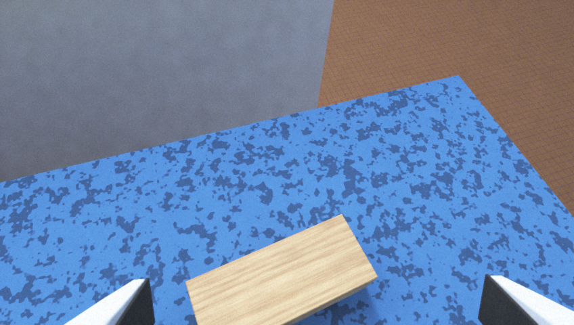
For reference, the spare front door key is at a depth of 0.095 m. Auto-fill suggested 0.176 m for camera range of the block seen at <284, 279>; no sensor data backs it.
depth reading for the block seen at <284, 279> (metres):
0.221
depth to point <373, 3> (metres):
1.576
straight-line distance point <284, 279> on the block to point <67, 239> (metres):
0.181
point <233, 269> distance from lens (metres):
0.223
